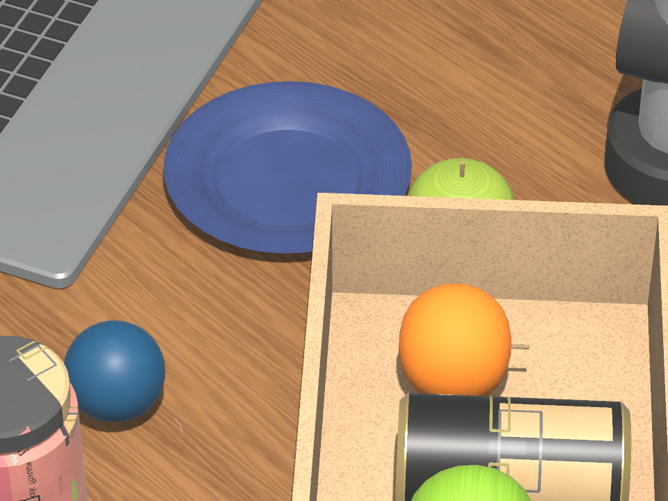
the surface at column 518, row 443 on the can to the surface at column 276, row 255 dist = 0.8 ft
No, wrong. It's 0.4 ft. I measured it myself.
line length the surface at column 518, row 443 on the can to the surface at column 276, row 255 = 0.4 ft
